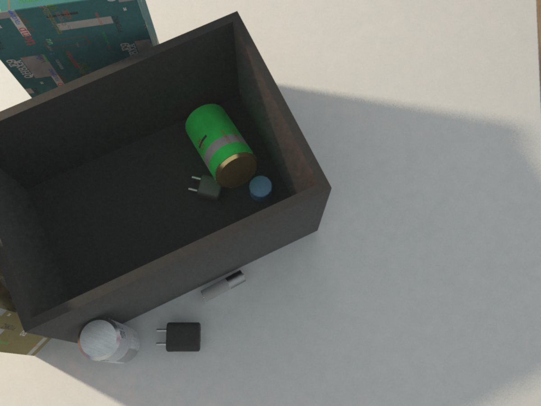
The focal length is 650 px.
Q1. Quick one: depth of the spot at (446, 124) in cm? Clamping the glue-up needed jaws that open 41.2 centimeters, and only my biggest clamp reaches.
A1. Roughly 101.5 centimeters

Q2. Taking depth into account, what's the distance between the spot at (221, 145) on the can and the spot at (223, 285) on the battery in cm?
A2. Roughly 20 centimeters

